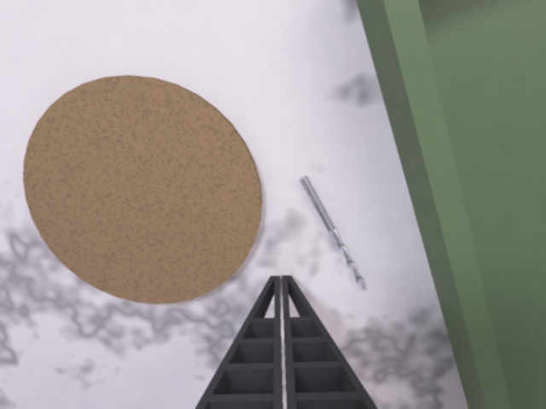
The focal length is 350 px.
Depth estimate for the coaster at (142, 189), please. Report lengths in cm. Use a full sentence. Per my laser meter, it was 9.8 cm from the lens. The z-distance from the camera to the coaster at (142, 189) is 9.8 cm.
